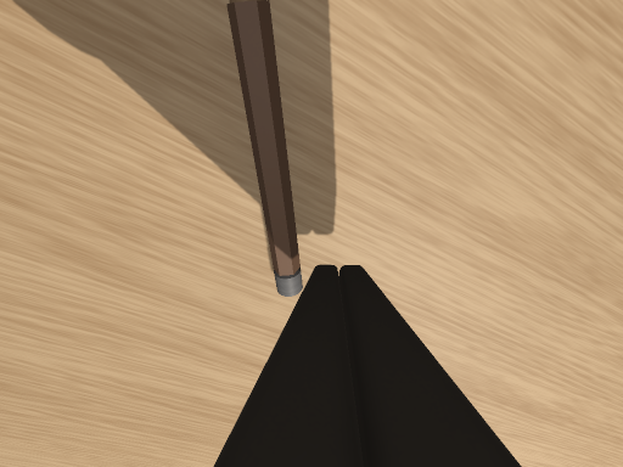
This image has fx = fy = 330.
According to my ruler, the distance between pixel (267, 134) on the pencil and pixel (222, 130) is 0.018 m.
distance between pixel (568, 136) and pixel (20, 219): 0.191 m
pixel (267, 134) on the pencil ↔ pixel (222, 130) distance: 0.018 m
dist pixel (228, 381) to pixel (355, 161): 0.138 m
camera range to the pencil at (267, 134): 0.093 m
